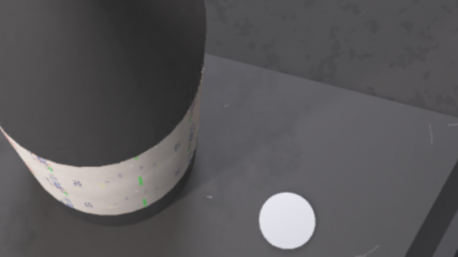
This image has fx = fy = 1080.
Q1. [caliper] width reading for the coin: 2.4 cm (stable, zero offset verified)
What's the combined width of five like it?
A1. 12 cm

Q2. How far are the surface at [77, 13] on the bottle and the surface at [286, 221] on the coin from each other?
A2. 24.4 cm

